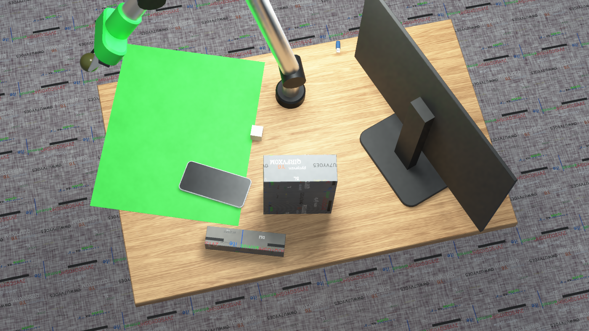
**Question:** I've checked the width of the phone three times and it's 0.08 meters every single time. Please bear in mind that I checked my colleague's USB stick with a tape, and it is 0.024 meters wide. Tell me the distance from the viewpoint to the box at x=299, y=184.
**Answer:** Depth: 2.17 meters.

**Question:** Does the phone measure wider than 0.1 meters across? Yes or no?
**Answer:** no

